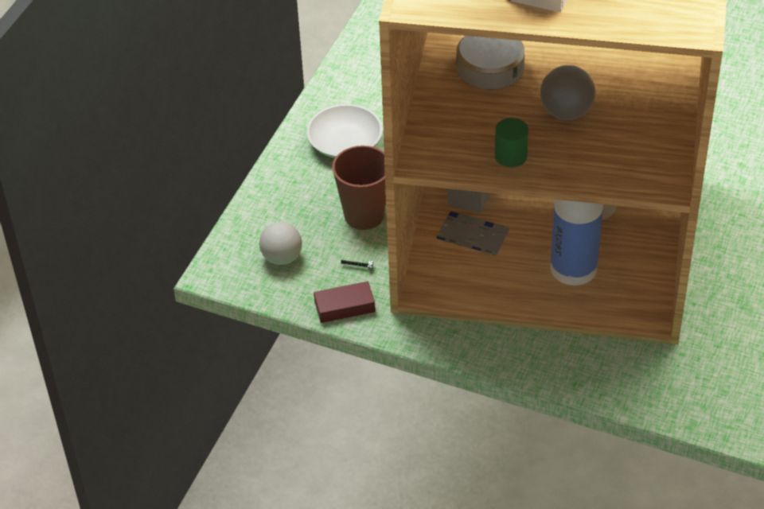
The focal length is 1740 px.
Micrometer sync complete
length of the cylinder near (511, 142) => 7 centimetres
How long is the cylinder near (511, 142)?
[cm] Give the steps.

Real size ≈ 7.0 cm (your figure)
No estimate is needed, so the answer is 7.0 cm.
